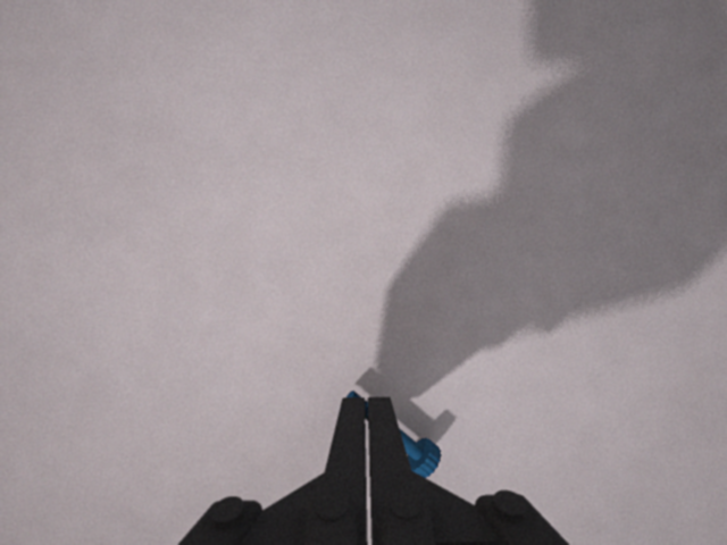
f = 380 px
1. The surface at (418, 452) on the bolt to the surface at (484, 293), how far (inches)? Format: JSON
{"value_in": 2}
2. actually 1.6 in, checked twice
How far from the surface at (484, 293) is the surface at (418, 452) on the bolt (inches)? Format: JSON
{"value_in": 1.6}
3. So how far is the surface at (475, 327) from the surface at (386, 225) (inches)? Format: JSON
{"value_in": 1.3}
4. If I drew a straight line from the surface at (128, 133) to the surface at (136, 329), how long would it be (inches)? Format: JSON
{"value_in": 1.6}
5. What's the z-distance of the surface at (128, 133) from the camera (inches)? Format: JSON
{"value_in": 3}
